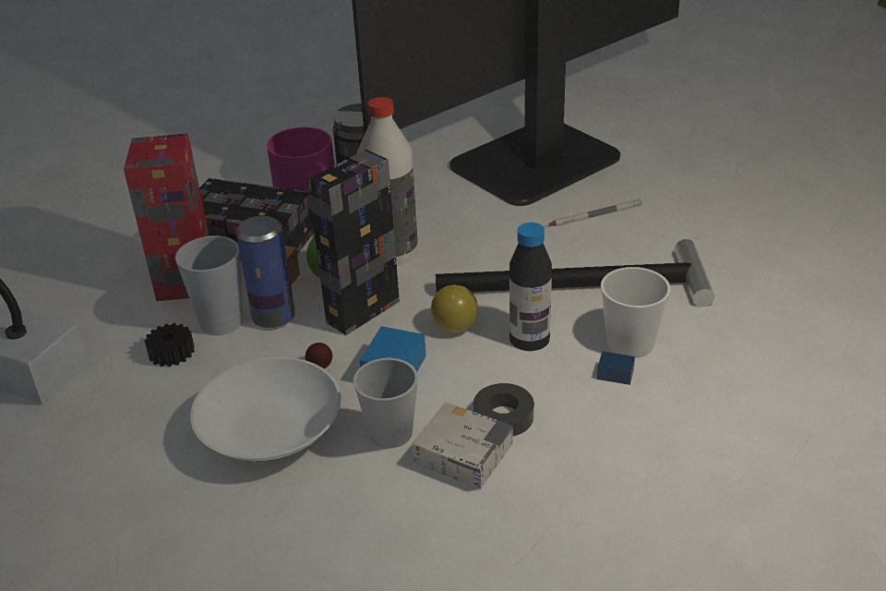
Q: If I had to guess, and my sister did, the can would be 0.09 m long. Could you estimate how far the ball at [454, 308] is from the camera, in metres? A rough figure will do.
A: Roughly 1.22 m
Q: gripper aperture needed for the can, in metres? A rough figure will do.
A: Roughly 0.05 m
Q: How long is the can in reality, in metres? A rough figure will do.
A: Roughly 0.14 m
